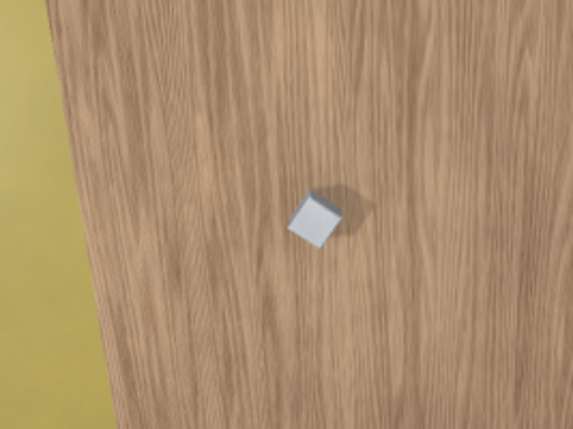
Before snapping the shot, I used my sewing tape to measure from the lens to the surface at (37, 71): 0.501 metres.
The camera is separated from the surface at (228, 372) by 0.559 metres.
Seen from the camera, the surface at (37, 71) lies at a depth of 0.501 metres.
